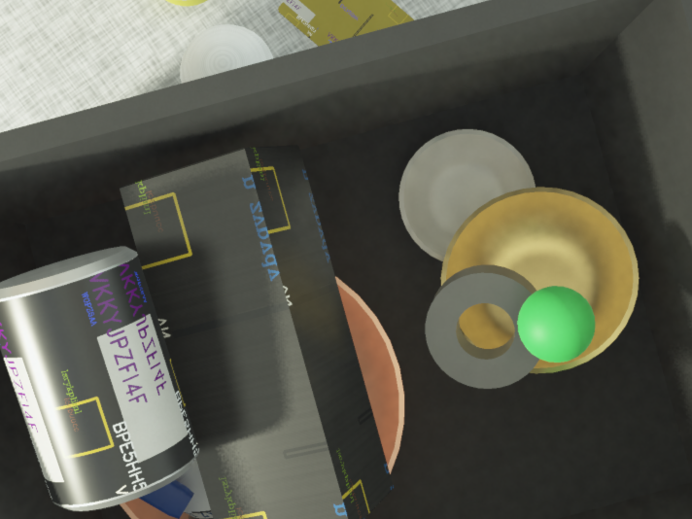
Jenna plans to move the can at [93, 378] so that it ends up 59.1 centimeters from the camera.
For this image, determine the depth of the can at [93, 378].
About 50.4 centimeters.

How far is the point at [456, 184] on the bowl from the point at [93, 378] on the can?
About 30.4 centimeters.

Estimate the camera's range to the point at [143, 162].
About 61.7 centimeters.

